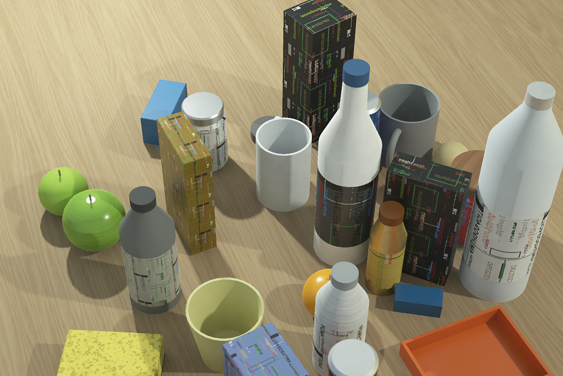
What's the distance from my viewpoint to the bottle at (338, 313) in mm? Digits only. 1042
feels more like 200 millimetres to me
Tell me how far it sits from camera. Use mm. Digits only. 1042
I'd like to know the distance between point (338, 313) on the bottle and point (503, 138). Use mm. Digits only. 265
